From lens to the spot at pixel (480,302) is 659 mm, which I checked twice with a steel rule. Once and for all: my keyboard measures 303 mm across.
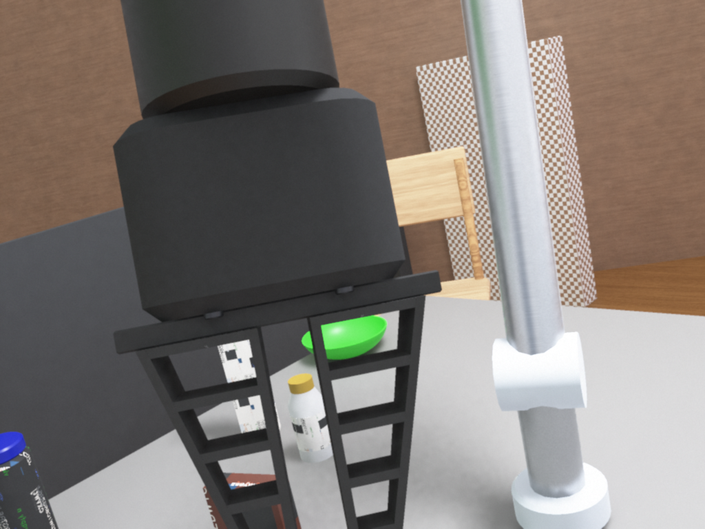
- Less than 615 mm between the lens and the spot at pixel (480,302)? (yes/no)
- no
